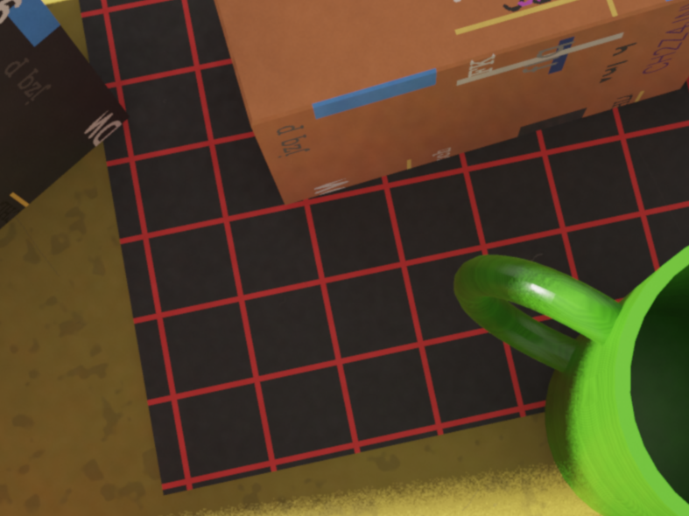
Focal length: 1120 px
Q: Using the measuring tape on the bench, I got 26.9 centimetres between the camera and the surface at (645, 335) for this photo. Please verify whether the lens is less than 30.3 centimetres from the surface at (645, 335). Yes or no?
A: yes
